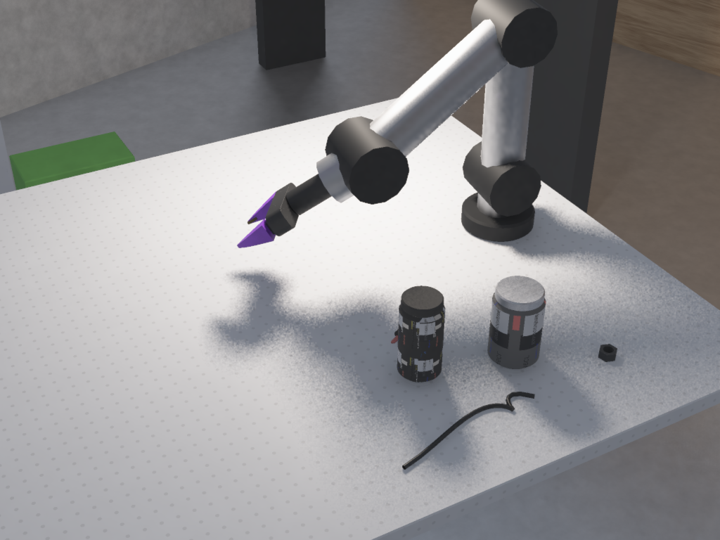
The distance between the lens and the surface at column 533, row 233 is 1.9 meters.
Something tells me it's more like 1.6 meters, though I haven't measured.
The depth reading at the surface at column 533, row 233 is 1.9 meters.
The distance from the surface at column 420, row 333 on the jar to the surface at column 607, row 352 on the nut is 0.3 meters.
